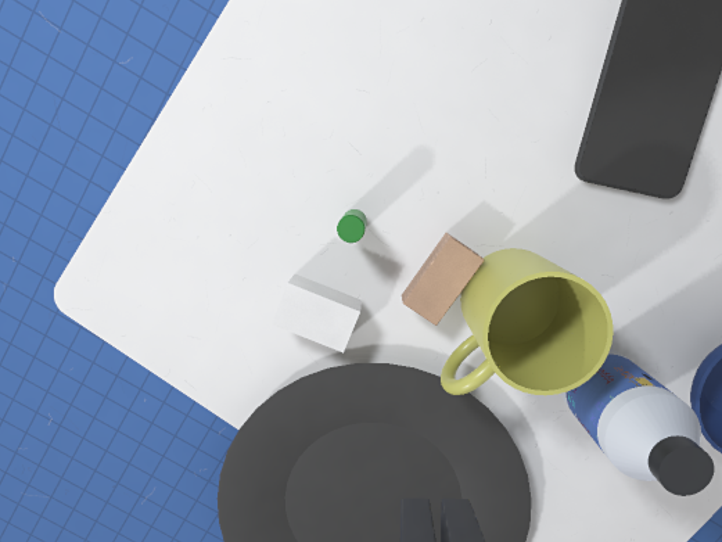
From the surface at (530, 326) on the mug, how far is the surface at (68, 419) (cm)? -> 37.5 cm
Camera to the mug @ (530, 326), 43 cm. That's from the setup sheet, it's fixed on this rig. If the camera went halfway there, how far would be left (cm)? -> 21.5 cm
